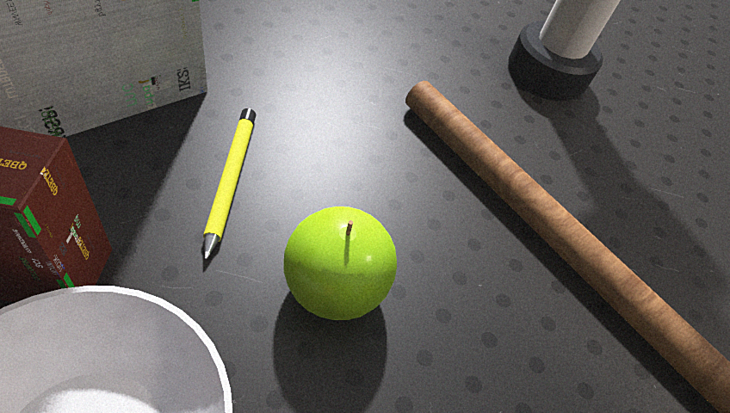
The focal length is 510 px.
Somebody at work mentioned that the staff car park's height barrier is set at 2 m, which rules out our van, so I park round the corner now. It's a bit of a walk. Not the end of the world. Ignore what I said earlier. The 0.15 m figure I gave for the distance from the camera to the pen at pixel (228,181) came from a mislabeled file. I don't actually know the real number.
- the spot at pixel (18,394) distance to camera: 0.237 m
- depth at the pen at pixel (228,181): 0.328 m
